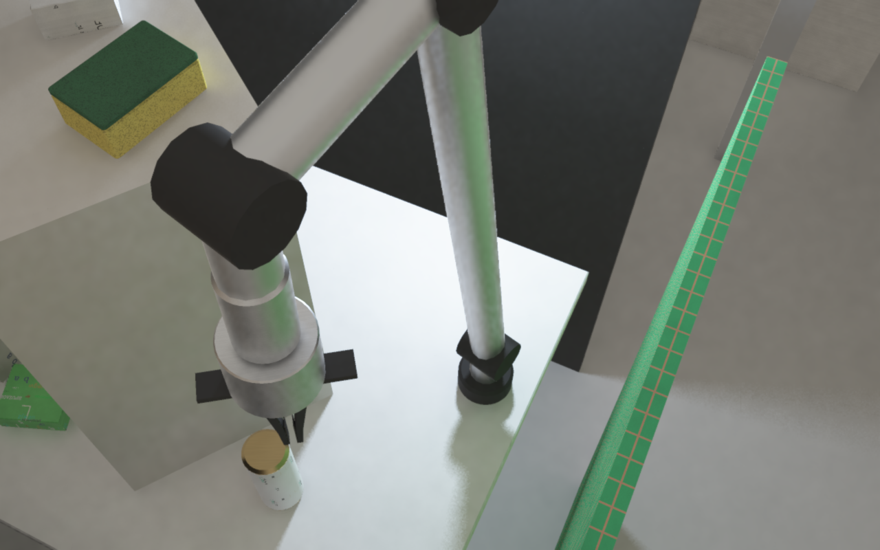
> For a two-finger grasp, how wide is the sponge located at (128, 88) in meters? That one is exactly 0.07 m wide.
0.07 m
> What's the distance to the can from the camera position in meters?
0.88 m
